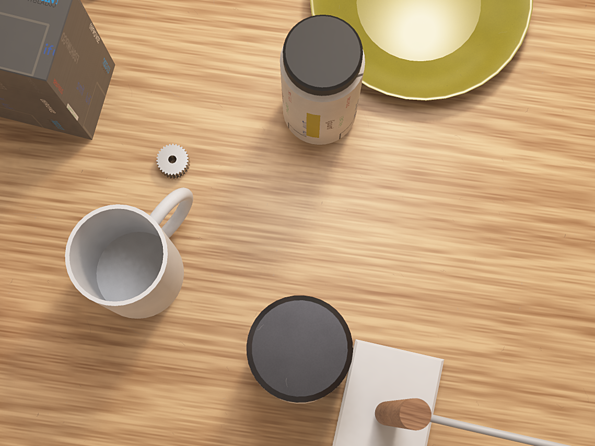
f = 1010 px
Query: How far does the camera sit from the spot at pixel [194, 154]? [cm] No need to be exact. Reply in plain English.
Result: About 83 cm from the camera.
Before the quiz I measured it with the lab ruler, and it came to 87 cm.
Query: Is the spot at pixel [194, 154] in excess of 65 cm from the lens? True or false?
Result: True
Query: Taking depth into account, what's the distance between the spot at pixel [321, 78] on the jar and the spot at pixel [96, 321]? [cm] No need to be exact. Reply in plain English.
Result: It comes to 29 cm.
